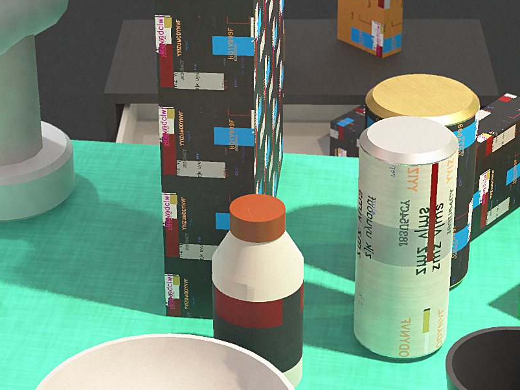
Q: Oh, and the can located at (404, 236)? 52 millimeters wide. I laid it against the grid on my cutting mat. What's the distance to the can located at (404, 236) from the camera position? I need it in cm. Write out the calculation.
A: Physical size ≈ 5.2 cm, as given
Opposite edges: (356, 235), (452, 240)
Size in pixels = √((452 - 356)² + (240 - 235)²) = 96 px
Focal length ≈ 1500 px
Distance from the camera = focal length · physical size / size in pixels = 1500 · 5.2 / 96 = 81.2 cm
